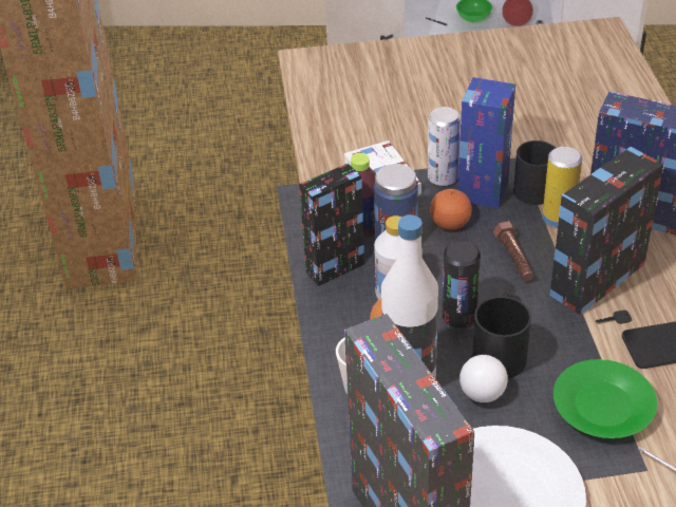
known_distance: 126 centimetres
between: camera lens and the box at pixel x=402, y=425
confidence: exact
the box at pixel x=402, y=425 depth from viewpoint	126 centimetres
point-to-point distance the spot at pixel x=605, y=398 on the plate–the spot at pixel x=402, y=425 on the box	49 centimetres
